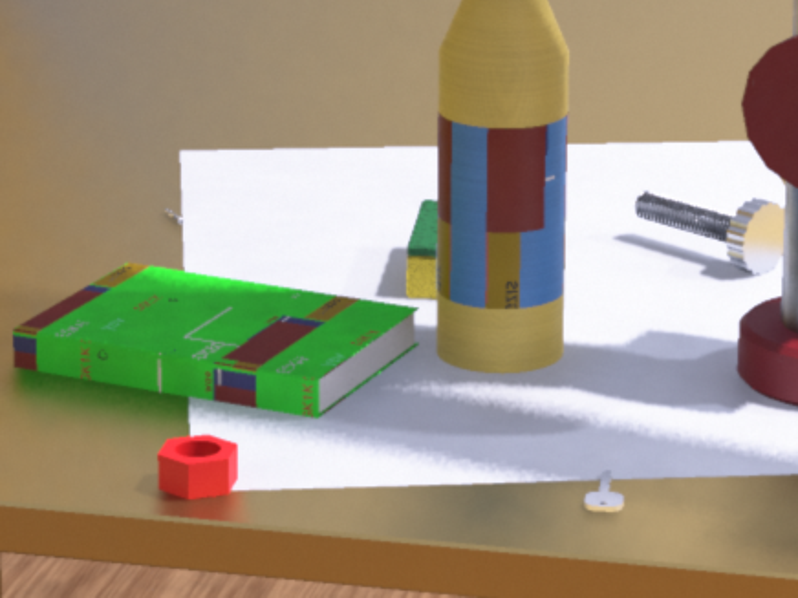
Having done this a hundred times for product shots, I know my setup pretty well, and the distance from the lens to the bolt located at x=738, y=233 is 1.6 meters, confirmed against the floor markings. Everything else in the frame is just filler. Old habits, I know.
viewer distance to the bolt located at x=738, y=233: 1.6 meters
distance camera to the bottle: 1.5 meters
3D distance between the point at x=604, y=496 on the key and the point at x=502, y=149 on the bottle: 0.2 meters
